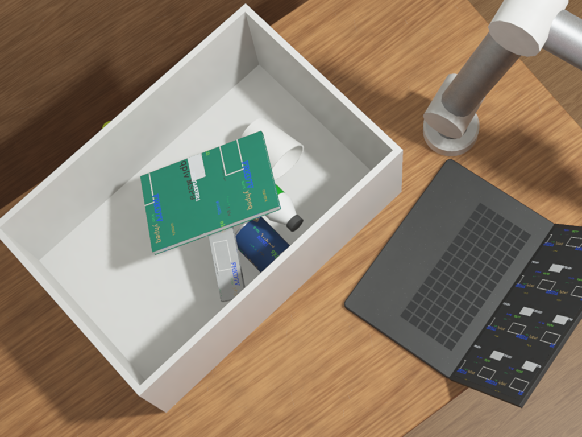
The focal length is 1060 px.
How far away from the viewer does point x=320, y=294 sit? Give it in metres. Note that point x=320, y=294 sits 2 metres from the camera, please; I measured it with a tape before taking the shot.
2 m.

